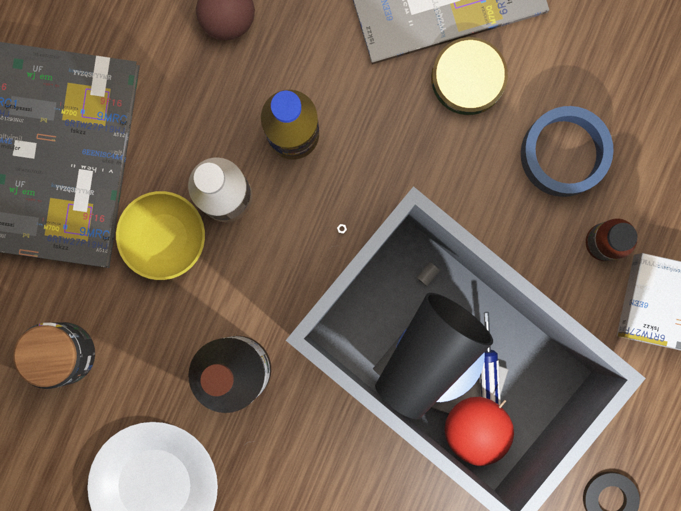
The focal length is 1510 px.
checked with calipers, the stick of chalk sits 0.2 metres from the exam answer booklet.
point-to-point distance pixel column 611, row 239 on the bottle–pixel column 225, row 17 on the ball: 0.49 metres
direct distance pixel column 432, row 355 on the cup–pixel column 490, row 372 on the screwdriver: 0.18 metres
